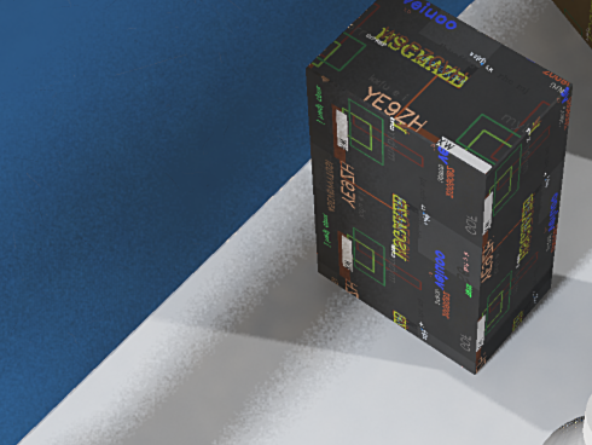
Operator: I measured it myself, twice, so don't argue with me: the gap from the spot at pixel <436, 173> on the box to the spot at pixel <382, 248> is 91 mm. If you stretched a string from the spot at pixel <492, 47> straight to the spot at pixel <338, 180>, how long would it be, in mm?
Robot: Approximately 103 mm
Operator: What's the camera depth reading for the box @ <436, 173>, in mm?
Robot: Approximately 850 mm
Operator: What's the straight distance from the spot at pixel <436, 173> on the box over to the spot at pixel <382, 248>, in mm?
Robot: 91 mm
